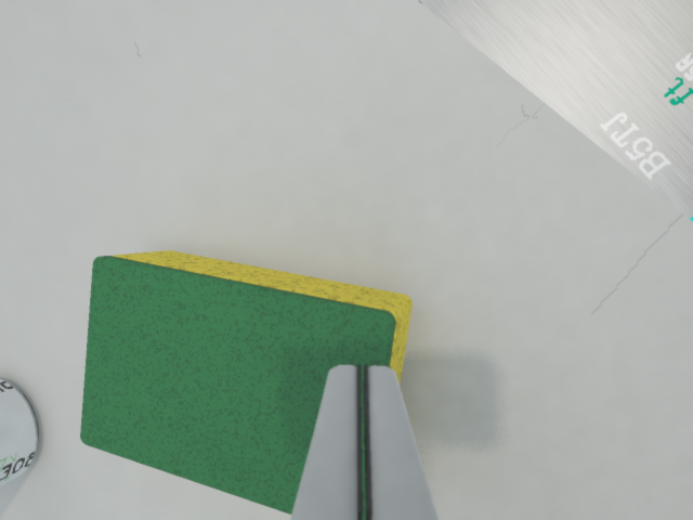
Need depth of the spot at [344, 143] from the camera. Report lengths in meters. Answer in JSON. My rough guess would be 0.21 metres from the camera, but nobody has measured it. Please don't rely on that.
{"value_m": 0.175}
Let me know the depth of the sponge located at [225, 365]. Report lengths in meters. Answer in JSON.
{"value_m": 0.15}
